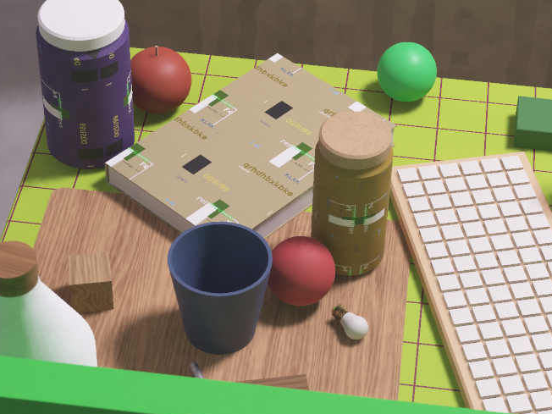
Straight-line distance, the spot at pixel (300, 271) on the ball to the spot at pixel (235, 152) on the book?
17.9 cm
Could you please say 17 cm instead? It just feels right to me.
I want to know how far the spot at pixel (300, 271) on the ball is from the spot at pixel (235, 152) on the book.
17.9 cm
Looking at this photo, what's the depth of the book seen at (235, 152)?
141.7 cm
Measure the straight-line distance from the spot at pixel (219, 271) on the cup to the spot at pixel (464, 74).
59.1 cm
